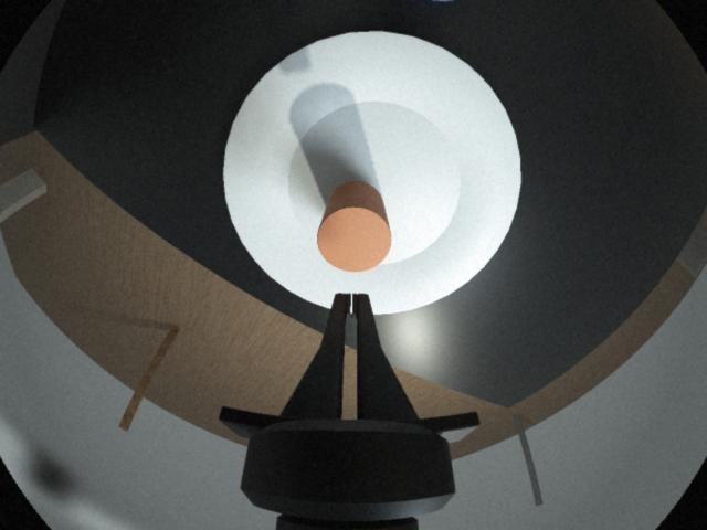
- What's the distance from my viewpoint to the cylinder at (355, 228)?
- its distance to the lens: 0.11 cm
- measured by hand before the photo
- 0.11 cm can't be right. It looks like about 15.1 cm.
